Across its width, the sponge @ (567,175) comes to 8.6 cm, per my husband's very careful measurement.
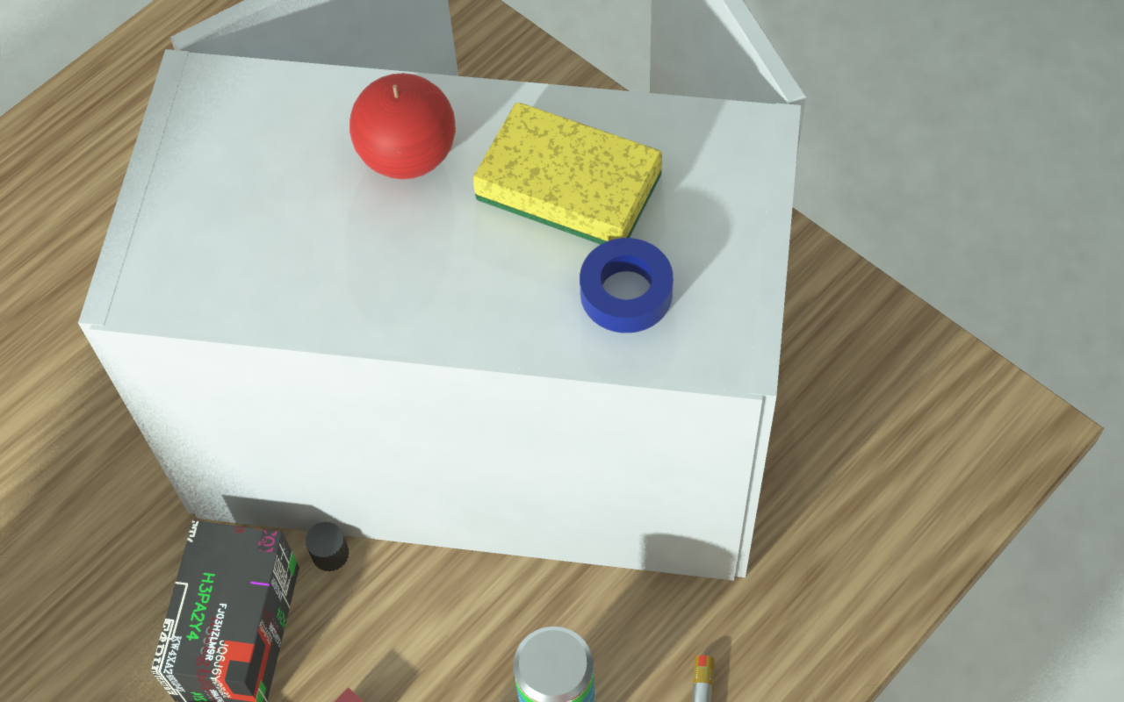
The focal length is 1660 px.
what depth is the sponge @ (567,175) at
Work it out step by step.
True size ~ 8.6 cm (your figure)
Endpoints: (549, 226), (585, 125)
Size in pixels = sqrt((585 - 549)**2 + (226 - 125)**2) = 107 px
Depth = focal length * true size / size in pixels = 1660 * 8.6 / 107 = 133.4 cm
